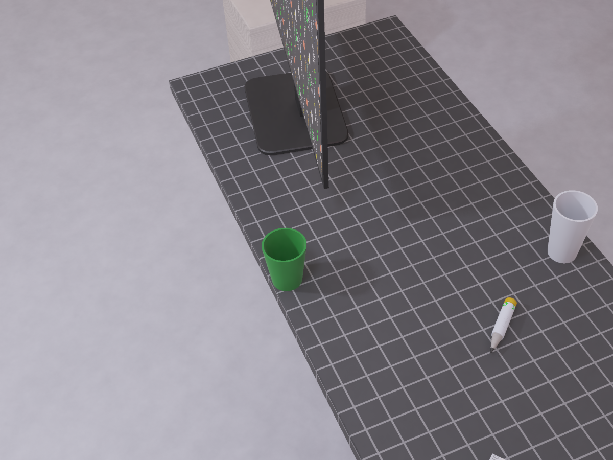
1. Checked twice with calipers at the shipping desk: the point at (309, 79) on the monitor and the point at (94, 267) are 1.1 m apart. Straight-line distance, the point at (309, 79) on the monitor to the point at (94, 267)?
1.1 m
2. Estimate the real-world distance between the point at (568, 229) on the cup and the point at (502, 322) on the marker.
about 0.17 m
